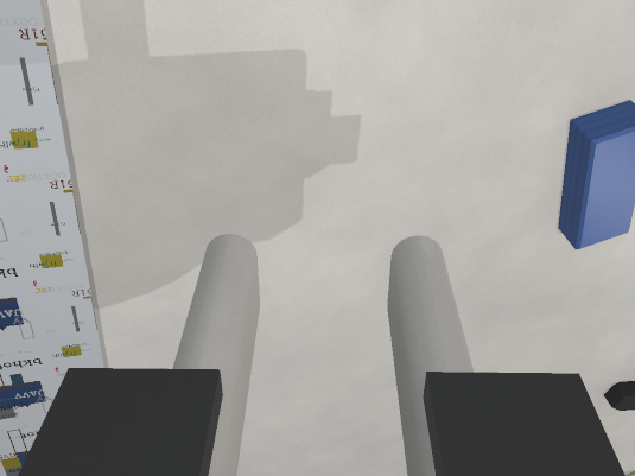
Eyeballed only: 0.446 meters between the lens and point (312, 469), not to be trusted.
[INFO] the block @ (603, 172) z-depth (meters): 0.238
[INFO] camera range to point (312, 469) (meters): 0.372
